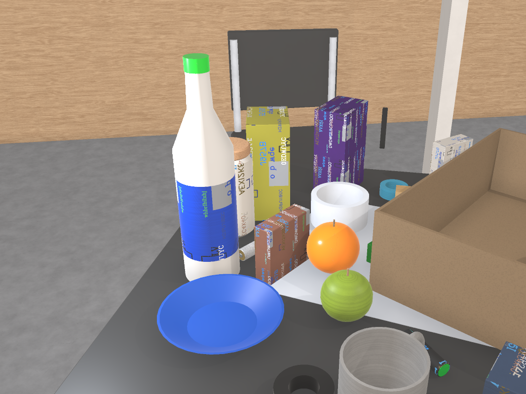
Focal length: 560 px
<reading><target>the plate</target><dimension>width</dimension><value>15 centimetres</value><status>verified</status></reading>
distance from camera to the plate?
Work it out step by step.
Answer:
True span = 15.0 cm (given)
Endpoints: (157, 318), (283, 310)
Span in pixels = sqrt((283 - 157)^2 + (318 - 310)^2) = 126 px
Depth = focal length * true span / span in pixels = 560 * 15.0 / 126 = 66.7 cm
